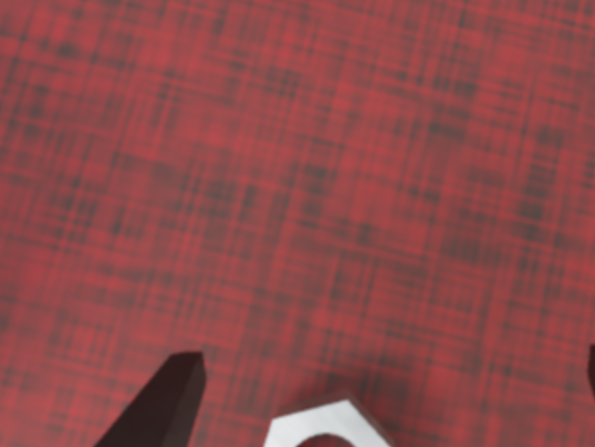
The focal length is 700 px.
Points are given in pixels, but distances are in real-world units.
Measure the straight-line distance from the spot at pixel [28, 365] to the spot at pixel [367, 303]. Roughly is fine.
0.09 m
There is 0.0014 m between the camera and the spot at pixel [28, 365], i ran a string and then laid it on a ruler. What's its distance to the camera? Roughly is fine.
It looks closer to 0.2 m, so I'd double-check that 0.0014 m.
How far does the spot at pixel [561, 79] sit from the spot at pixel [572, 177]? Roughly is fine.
0.03 m
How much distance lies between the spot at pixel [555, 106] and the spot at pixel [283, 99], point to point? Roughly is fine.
0.08 m
